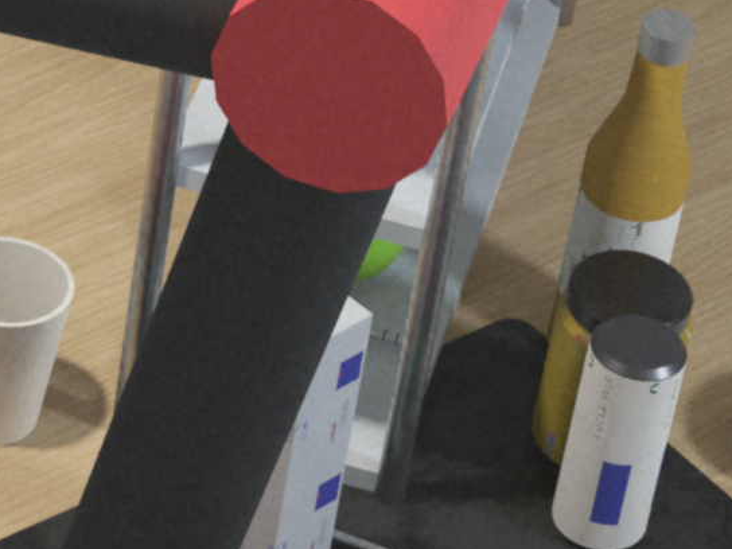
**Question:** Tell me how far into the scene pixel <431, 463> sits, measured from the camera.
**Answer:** Approximately 2.45 metres.

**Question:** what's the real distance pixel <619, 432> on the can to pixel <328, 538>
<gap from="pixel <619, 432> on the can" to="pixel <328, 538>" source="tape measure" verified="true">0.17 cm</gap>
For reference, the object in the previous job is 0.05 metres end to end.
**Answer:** That 0.17 cm doesn't fit this picture. I'd estimate 0.17 metres.

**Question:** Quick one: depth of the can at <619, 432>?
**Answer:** Approximately 2.35 metres.

